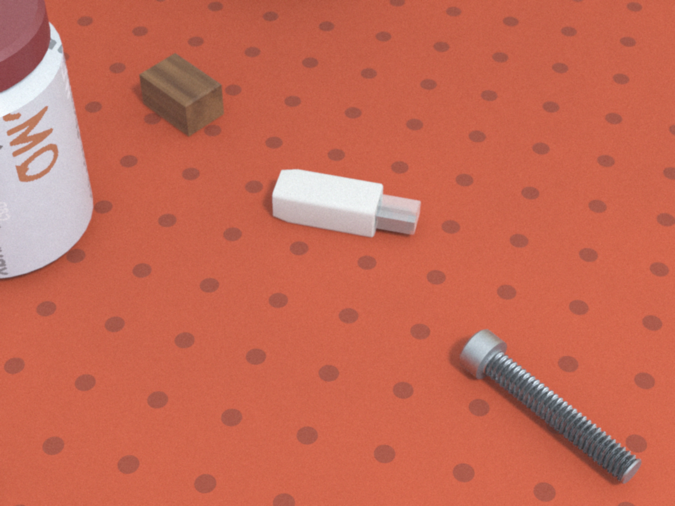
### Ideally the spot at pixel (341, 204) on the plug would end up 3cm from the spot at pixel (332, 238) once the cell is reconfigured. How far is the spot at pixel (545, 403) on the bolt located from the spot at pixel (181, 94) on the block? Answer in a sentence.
The spot at pixel (545, 403) on the bolt and the spot at pixel (181, 94) on the block are 19.4cm apart.

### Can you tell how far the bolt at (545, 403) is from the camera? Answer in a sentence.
The camera is separated from the bolt at (545, 403) by 39.8cm.

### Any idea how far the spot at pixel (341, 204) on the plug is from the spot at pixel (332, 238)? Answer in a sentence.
Measured point to point, the spot at pixel (341, 204) on the plug and the spot at pixel (332, 238) are 1.6cm apart.

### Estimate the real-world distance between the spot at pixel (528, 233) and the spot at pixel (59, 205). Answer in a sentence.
The distance from the spot at pixel (528, 233) to the spot at pixel (59, 205) is 17.4cm.

